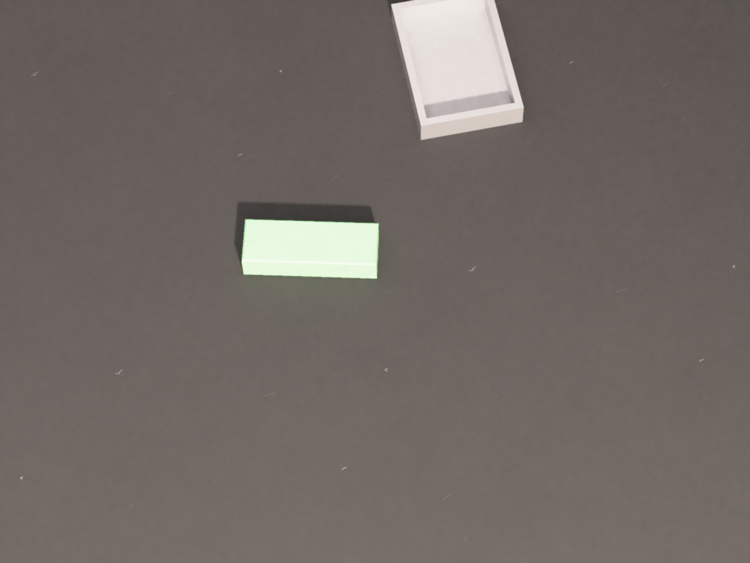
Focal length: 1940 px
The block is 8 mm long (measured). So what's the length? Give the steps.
8 mm can't be right, so I'll go by the picture.
Depth: about 116.2 cm
Edge pixels: (243, 246), (378, 250)
Size in the image = sqrt((378 - 243)^2 + (250 - 246)^2) = 135 px
True size = depth * size in the image / focal length = 116.2 * 135 / 1940 = 8.1 cm
